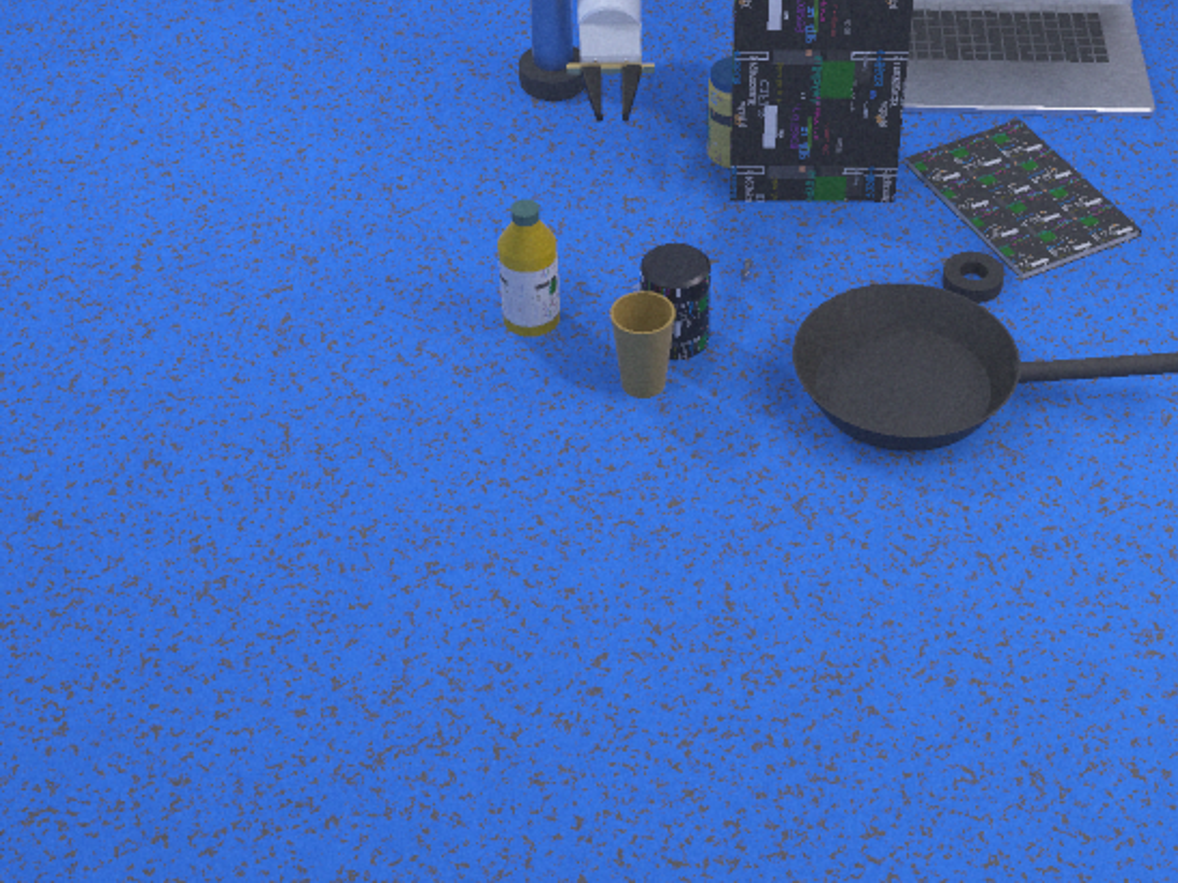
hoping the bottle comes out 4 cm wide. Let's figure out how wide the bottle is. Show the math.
Distance ≈ 224.3 cm
Edge pixels: (501, 270), (557, 267)
Apparent span = √((557 - 501)² + (270 - 267)²) = 56 px
Focal length ≈ 2100 px
Actual span = distance × apparent span / focal length = 224.3 × 56 / 2100 = 6.0 cm
